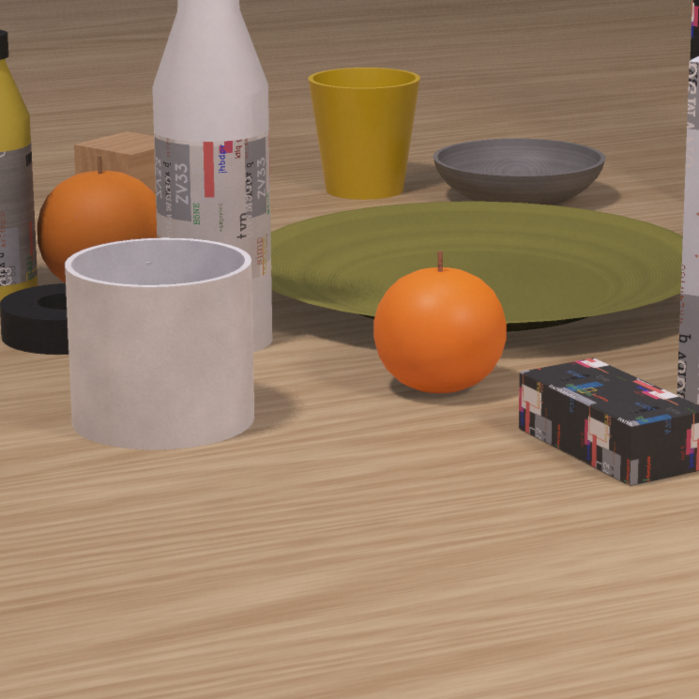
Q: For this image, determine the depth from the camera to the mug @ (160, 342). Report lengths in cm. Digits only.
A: 108.8
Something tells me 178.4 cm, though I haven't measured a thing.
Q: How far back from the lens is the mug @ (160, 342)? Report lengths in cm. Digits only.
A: 108.8
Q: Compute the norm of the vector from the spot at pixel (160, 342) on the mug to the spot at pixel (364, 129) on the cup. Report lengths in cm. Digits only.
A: 49
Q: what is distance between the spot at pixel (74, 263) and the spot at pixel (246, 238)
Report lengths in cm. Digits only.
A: 12.6
